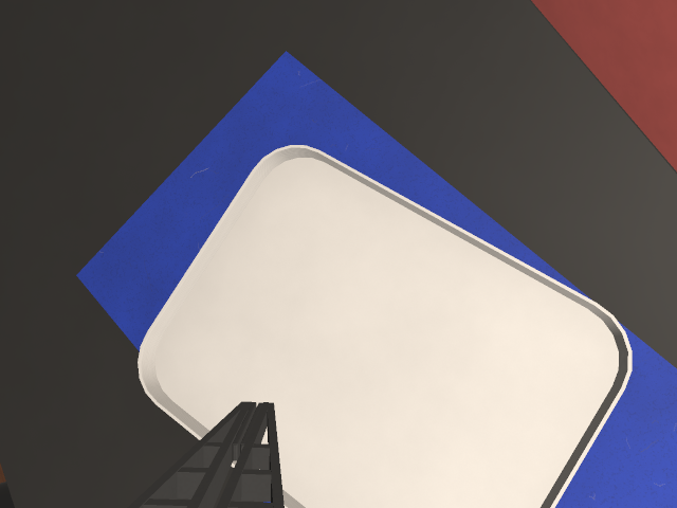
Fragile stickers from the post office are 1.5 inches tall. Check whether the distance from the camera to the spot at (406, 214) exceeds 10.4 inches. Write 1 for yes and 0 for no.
1

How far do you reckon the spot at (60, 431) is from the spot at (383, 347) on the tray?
~10.4 inches

